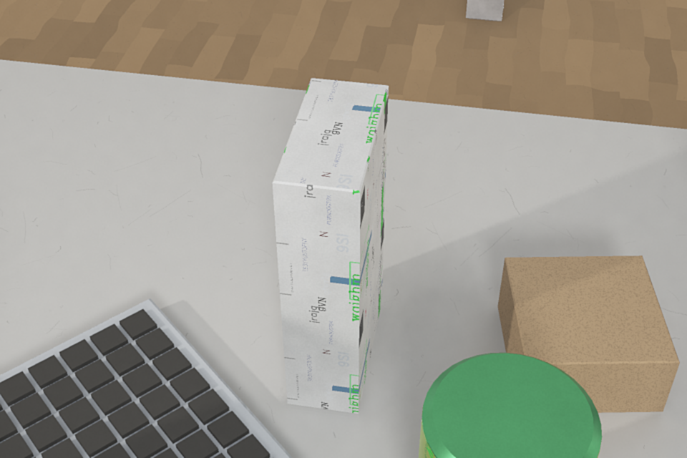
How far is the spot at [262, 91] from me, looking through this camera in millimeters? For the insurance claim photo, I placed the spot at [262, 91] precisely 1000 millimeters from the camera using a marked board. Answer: 1000 millimeters
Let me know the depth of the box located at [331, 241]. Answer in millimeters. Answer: 589 millimeters
